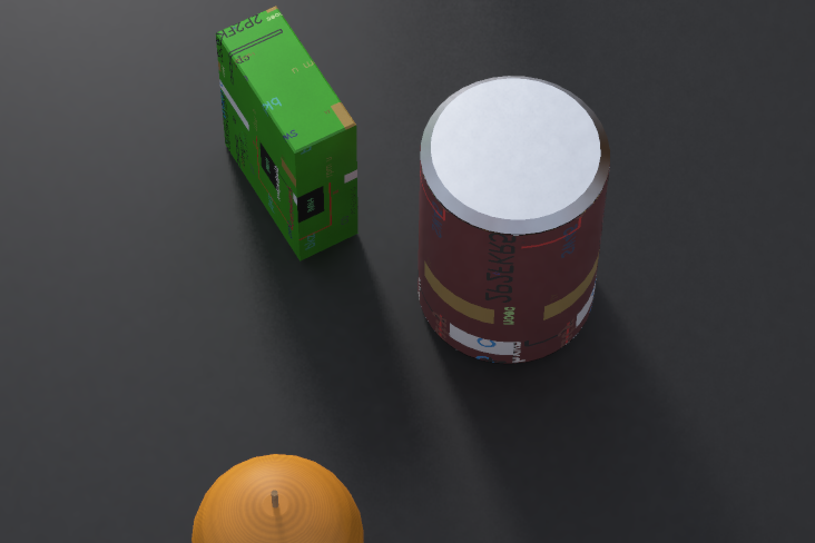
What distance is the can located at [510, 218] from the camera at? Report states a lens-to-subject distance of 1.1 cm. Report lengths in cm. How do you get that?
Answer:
1.1 cm can't be right, so I'll go by the picture.
True size ≈ 7.2 cm
Endpoints: (418, 217), (602, 221)
Apparent size = sqrt((602 - 418)^2 + (221 - 217)^2) = 184 px
Focal length ≈ 2780 px
Distance from the camera = focal length * true size / apparent size = 2780 * 7.2 / 184 = 108.8 cm
